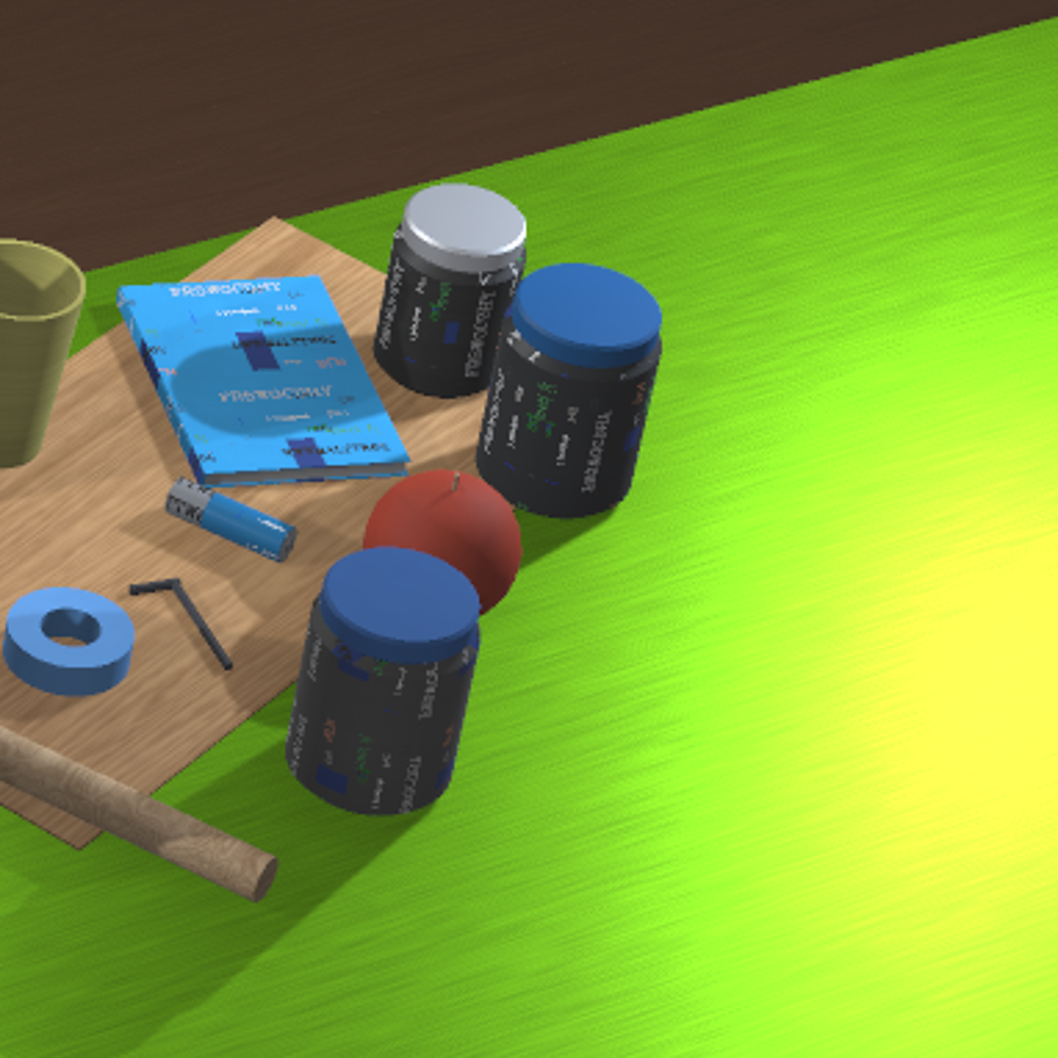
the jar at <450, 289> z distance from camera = 11.3 ft
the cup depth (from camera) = 11 ft
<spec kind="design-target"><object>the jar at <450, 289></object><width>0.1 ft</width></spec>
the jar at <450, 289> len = 0.4 ft
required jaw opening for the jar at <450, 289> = 0.2 ft
